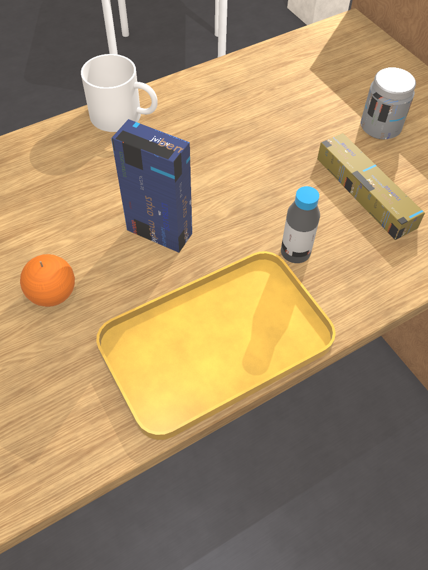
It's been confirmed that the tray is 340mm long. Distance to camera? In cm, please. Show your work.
Actual size = 34.0 cm (given)
Edge pixels: (119, 389), (307, 290)
Apparent size = sqrt((307 - 119)^2 + (389 - 290)^2) = 212 px
Focal length ≈ 600 px
Depth = focal length * actual size / apparent size = 600 * 34.0 / 212 = 96.2 cm
